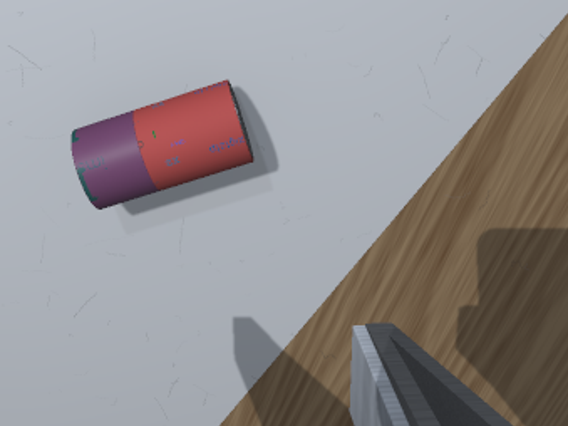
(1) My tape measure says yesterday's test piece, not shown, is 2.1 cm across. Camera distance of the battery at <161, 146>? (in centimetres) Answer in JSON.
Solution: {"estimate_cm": 21}
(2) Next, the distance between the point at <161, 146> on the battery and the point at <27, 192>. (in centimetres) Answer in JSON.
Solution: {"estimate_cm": 5.8}
